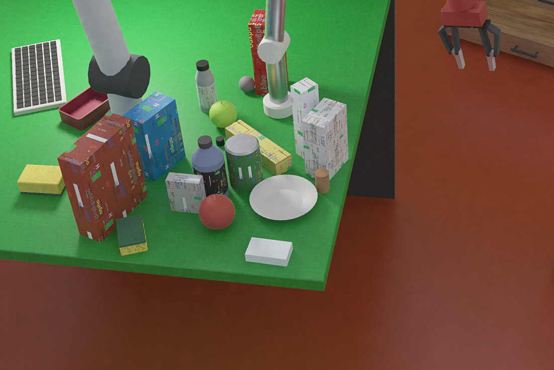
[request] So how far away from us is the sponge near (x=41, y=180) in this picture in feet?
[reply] 7 feet, roughly.
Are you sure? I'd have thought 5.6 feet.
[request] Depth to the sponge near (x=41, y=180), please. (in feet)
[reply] It's roughly 7 feet from the lens.
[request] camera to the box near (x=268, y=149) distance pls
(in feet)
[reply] Roughly 7.1 feet.
